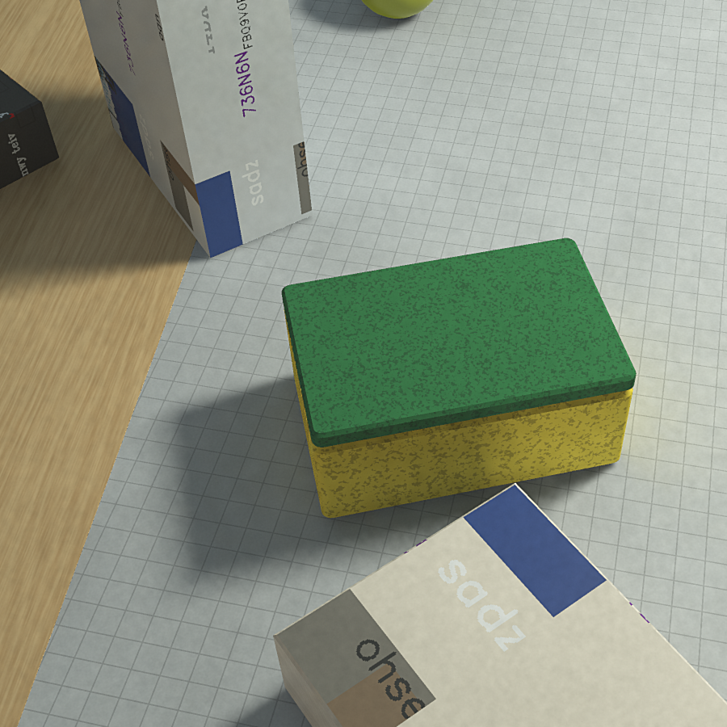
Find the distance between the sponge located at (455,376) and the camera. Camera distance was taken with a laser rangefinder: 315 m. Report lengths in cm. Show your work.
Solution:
315 m can't be right, so I'll go by the picture.
True span ≈ 9.1 cm
Opposite edges: (300, 403), (620, 340)
Span in pixels = √((620 - 300)² + (403 - 340)²) = 326 px
Focal length ≈ 1140 px
Depth = focal length × true span / span in pixels = 1140 × 9.1 / 326 = 31.8 cm
